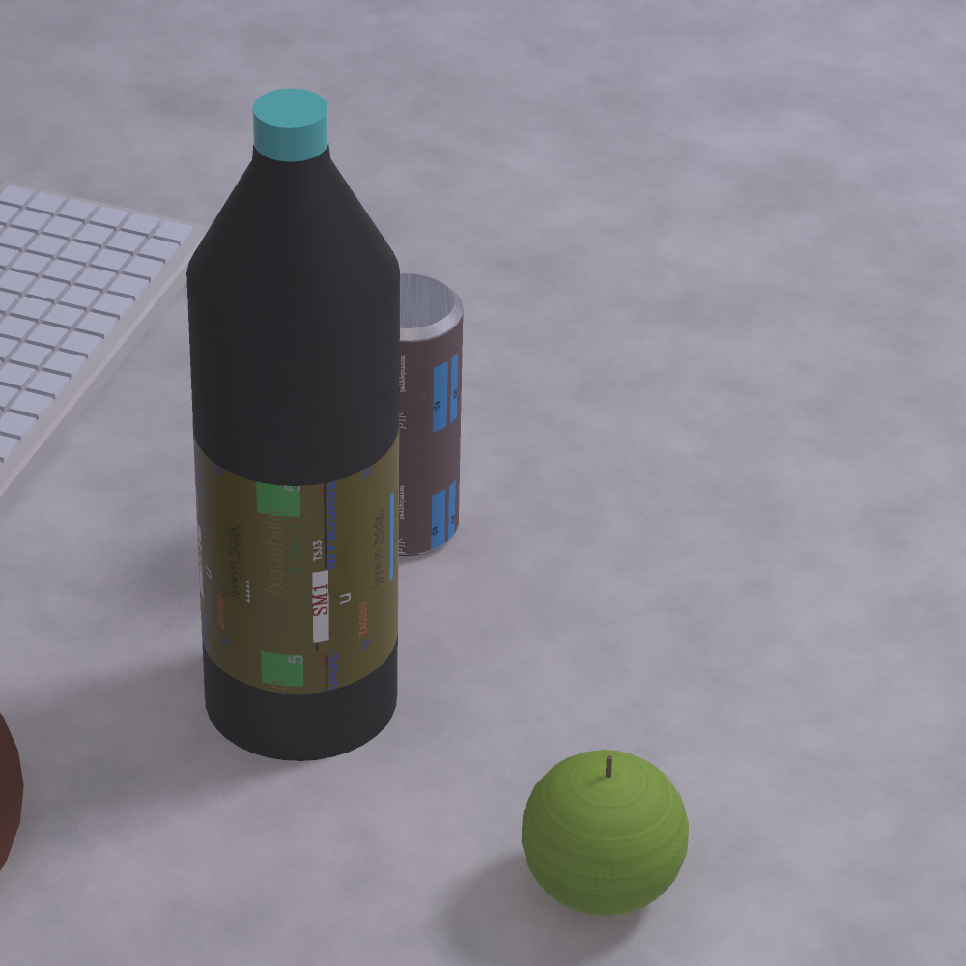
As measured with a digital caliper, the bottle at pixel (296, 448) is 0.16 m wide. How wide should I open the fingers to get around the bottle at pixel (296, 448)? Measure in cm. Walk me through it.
True size ~ 16.0 cm, as given
So the width is 16.0 cm.
